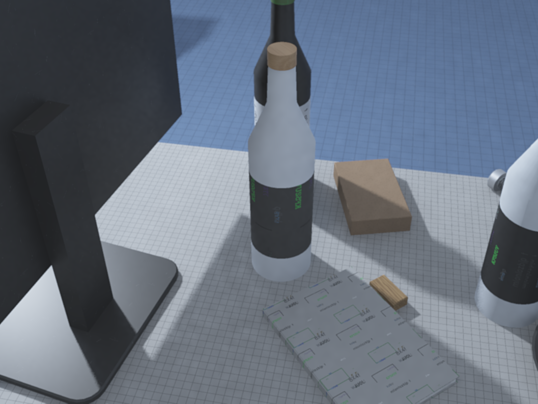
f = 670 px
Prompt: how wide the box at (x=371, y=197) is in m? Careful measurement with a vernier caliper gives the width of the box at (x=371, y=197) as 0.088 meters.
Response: 0.088

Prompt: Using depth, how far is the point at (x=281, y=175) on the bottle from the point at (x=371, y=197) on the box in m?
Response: 0.23

